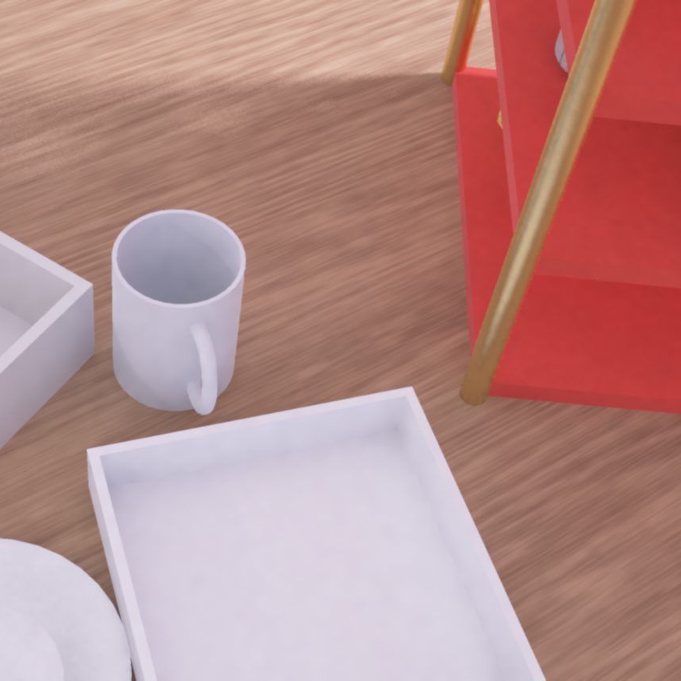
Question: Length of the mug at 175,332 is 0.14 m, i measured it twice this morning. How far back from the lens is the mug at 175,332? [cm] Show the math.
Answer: True span ~ 14.0 cm, as given
Endpoints: (162, 409), (184, 210)
Span in pixels = sqrt((184 - 162)**2 + (409 - 210)**2) = 200 px
Focal length ~ 1250 px
Depth = focal length * true span / span in pixels = 1250 * 14.0 / 200 = 87.5 cm
